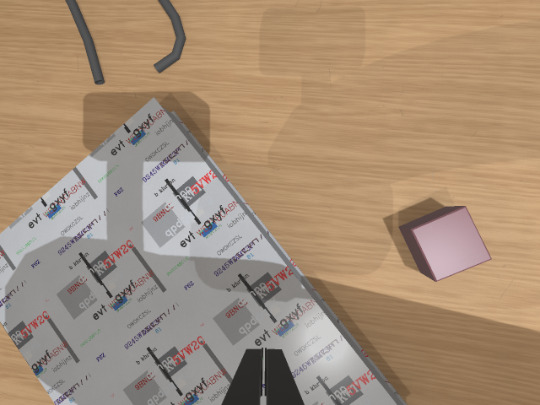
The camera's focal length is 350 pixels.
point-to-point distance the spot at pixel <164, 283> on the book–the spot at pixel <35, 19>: 20cm
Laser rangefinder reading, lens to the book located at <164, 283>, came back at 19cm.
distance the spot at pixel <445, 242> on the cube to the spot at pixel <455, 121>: 7.3cm
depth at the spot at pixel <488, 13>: 19.7cm
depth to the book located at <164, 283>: 19cm
